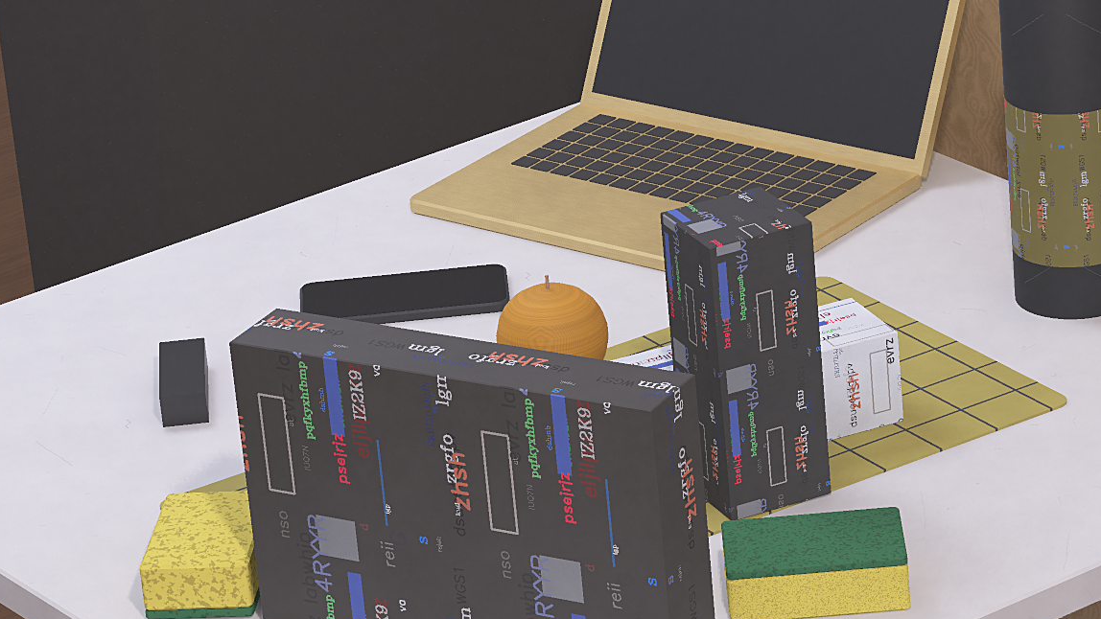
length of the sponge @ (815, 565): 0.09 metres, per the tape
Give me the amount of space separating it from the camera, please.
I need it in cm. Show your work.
Physical span ≈ 9.0 cm (given)
Endpoints: (725, 573), (906, 557)
Apparent span = √((906 − 725)² + (573 − 557)²) = 182 px
Focal length ≈ 5170 px
Distance from the camera = focal length × physical span / apparent span = 5170 × 9.0 / 182 = 255.7 cm
